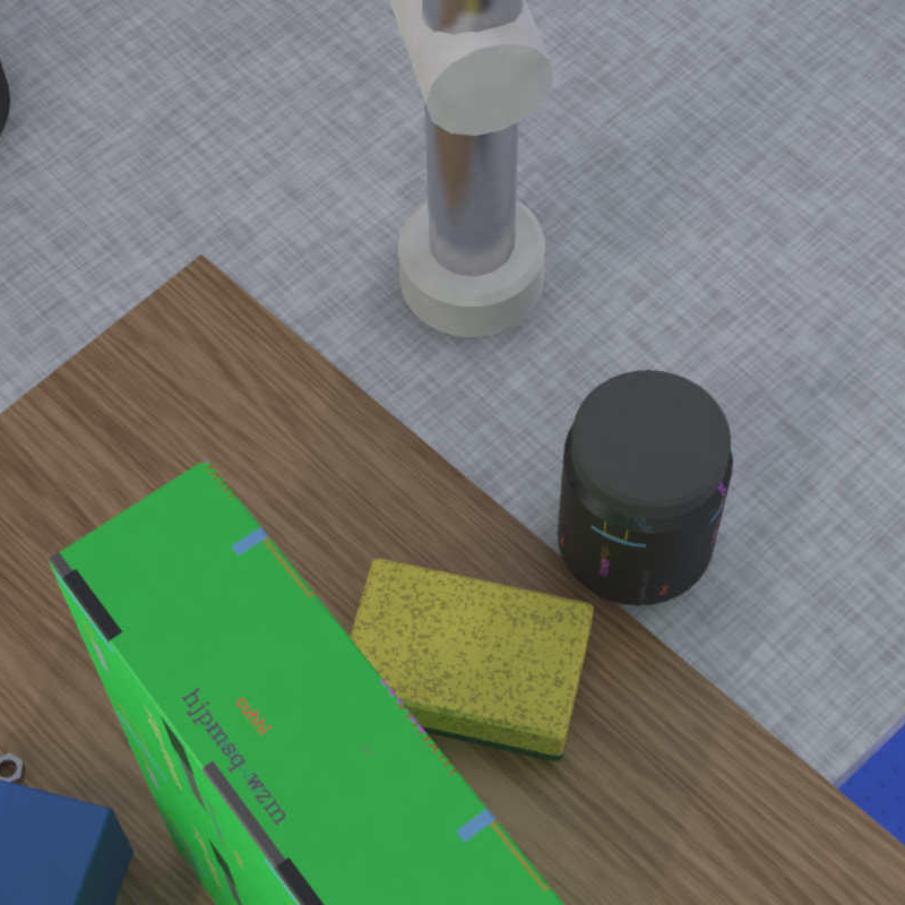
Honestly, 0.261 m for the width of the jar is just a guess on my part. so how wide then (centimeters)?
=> 7
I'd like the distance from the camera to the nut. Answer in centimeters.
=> 82.9
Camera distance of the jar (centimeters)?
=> 78.7
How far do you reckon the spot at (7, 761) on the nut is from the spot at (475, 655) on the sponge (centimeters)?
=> 21.1
